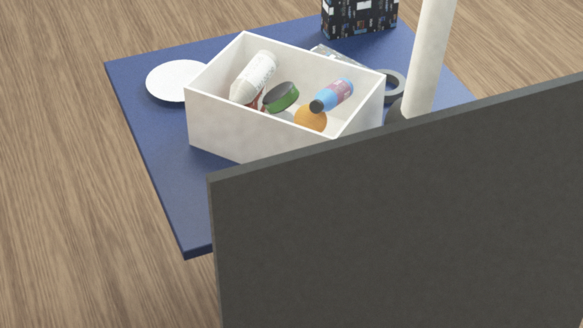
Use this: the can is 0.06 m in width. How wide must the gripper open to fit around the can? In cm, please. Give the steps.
Physical span = 6.0 cm (from the question)
Answer: 6.0 cm
